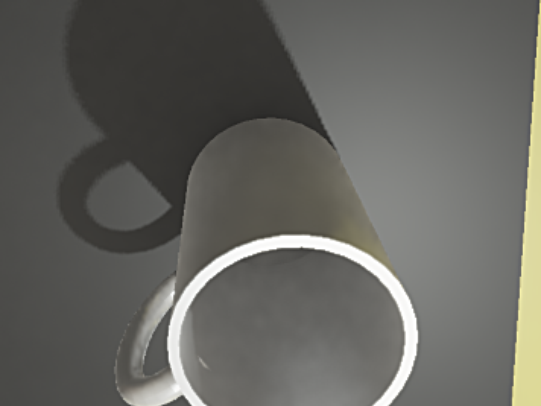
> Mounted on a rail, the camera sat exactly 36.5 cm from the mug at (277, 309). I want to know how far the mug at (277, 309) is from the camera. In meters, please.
0.365
